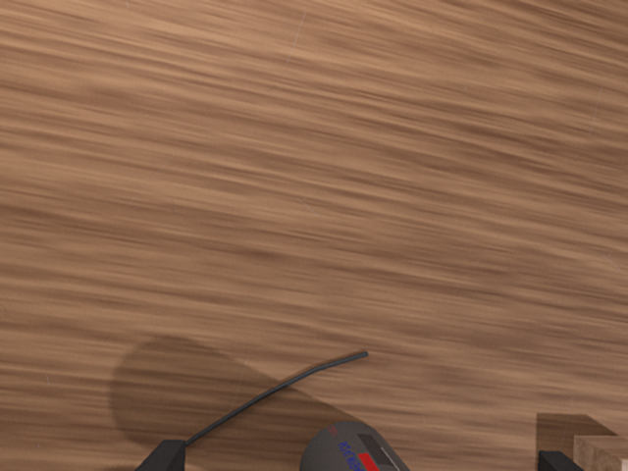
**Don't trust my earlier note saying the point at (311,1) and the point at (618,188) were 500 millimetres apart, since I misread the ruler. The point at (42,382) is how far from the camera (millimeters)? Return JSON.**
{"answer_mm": 261}

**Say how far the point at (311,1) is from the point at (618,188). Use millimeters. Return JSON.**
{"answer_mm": 290}

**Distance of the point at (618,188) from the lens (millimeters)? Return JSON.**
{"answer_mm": 345}

